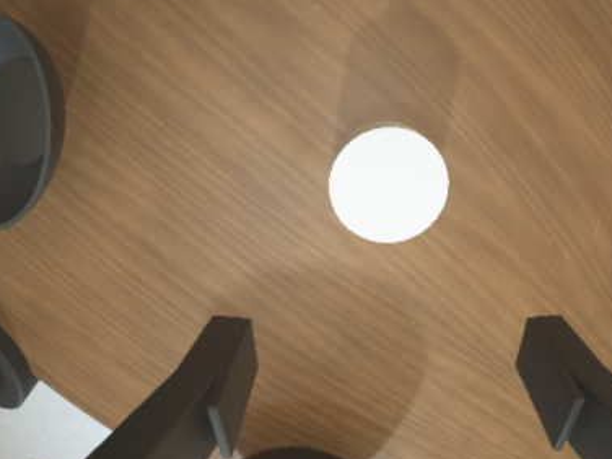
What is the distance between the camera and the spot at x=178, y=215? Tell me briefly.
215 millimeters.
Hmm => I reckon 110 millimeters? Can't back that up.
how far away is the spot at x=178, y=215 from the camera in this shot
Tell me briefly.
Looks like 215 millimeters.
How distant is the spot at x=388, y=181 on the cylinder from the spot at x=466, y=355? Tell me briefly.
About 134 millimeters apart.
